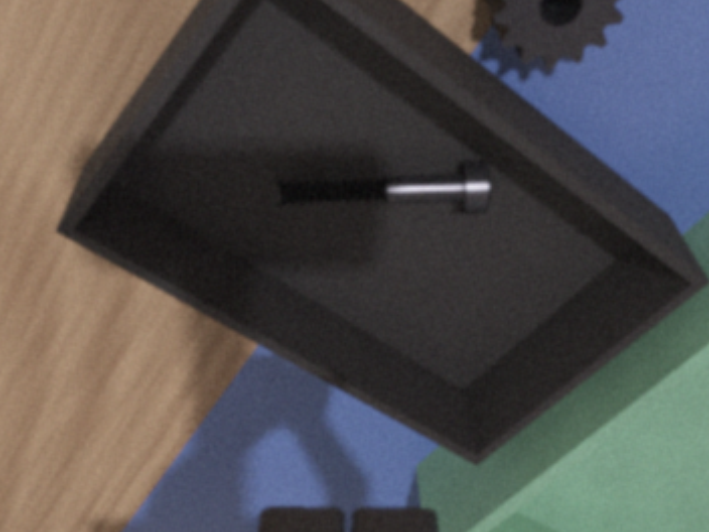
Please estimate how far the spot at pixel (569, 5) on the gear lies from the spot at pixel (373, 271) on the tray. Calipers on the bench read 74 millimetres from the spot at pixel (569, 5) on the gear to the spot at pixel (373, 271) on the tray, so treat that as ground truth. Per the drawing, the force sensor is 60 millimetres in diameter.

74 millimetres

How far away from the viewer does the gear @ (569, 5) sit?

164 millimetres

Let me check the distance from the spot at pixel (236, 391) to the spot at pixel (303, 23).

104 millimetres

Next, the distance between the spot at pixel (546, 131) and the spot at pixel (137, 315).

108 millimetres

